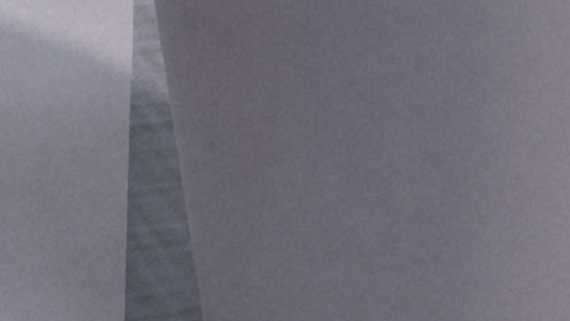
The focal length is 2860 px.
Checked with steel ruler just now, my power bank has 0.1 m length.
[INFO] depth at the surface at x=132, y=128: 0.543 m
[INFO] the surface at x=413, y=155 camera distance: 0.396 m
